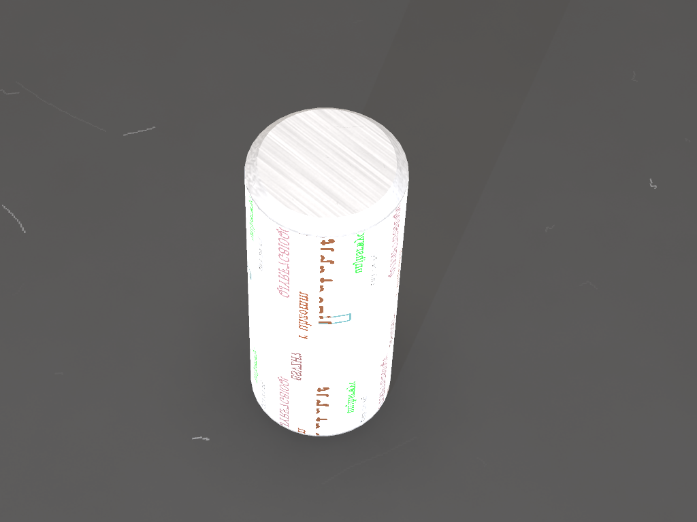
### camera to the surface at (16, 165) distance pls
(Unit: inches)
28.7in.

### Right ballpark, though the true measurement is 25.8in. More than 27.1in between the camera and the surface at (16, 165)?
No.

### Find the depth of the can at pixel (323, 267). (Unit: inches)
20in.

